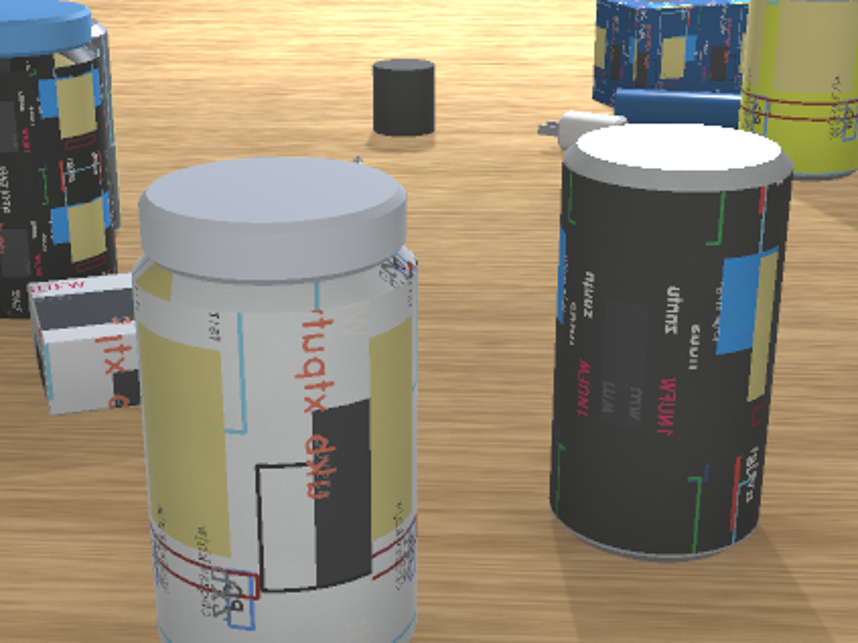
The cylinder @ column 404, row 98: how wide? 4.1 centimeters
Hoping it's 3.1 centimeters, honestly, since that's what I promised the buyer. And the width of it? 4.1 centimeters
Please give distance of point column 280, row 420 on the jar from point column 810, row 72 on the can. 58.1 centimeters
